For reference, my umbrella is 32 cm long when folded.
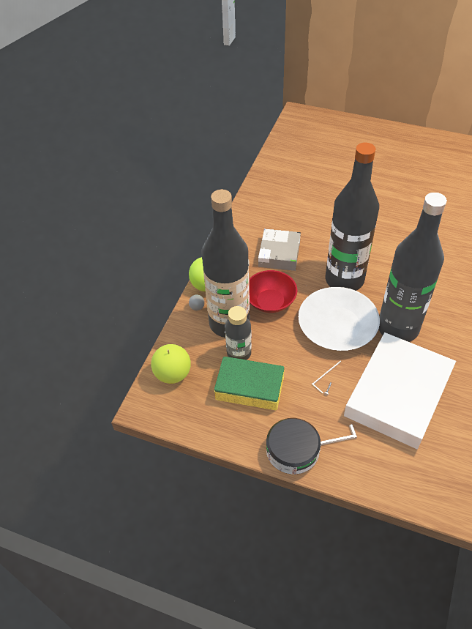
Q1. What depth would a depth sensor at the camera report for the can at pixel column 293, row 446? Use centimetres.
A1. approx. 97.4cm

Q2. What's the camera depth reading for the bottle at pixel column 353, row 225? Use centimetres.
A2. approx. 107.1cm

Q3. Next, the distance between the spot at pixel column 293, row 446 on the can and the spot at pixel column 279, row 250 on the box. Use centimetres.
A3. approx. 42.6cm

